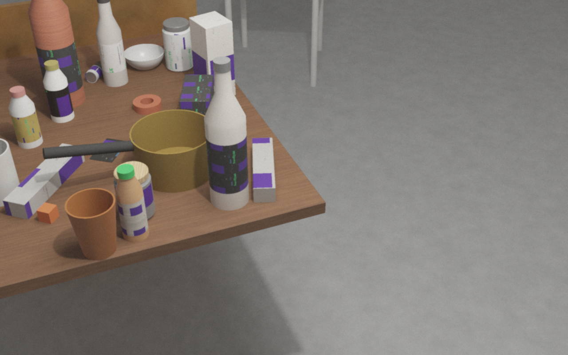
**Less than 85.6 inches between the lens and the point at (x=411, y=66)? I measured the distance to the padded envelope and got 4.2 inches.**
No

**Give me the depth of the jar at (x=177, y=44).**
It's 68.3 inches away.

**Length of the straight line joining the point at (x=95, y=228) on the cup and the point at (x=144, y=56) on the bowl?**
They're about 31.8 inches apart.

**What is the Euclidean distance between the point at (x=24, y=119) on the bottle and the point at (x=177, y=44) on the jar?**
Roughly 17.9 inches in a straight line.

